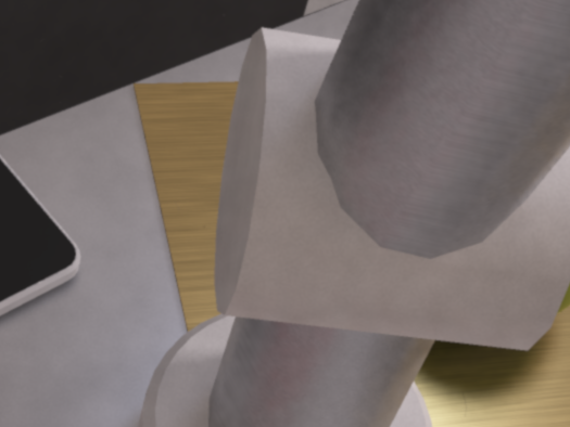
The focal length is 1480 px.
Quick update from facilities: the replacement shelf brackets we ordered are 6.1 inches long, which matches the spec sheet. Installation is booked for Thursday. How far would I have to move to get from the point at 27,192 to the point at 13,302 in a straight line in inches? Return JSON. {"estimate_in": 2.1}
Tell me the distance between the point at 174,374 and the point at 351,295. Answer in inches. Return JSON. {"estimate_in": 6.1}
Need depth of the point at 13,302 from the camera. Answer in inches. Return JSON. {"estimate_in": 23}
